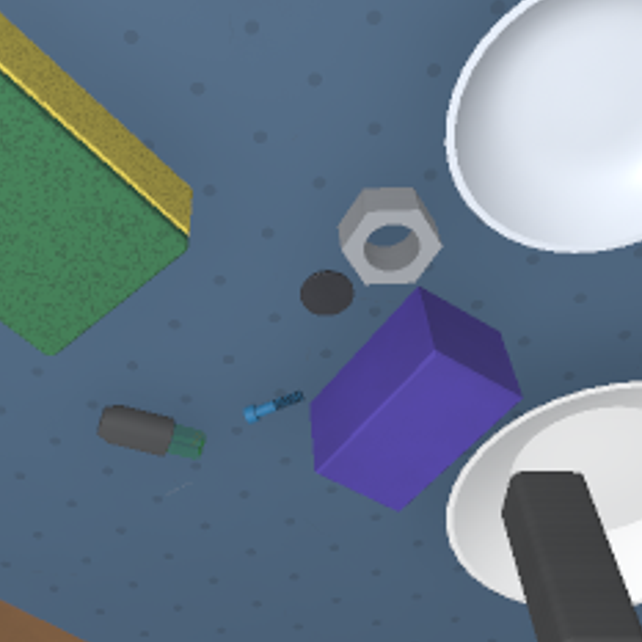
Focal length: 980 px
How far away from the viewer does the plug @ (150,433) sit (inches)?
Looks like 16.5 inches.
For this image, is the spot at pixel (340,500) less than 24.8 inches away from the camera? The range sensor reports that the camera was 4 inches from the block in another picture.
yes
